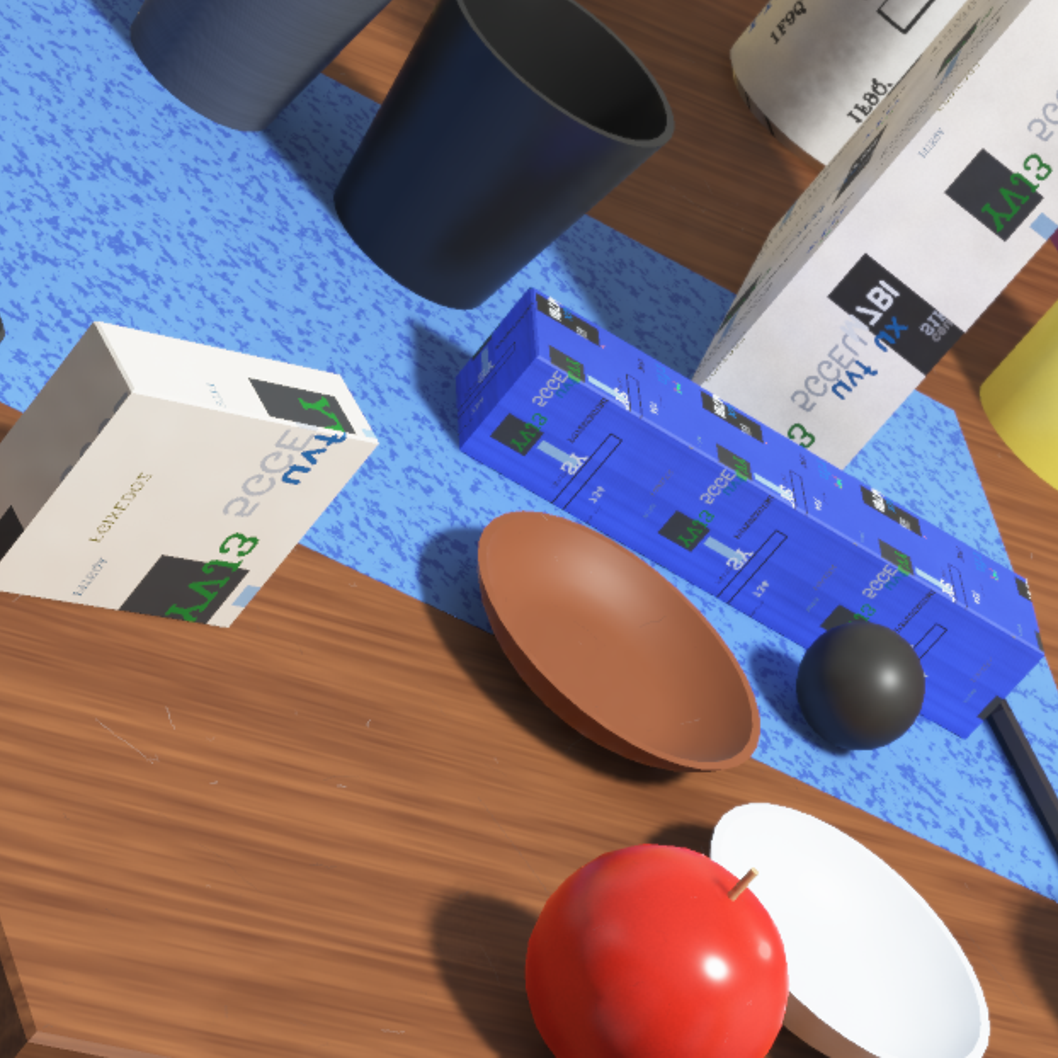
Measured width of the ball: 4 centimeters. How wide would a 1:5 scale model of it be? 0.8 centimeters
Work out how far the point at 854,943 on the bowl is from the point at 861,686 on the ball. 10.3 centimeters
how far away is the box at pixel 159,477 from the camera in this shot 112.9 centimeters
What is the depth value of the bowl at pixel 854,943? 126.9 centimeters
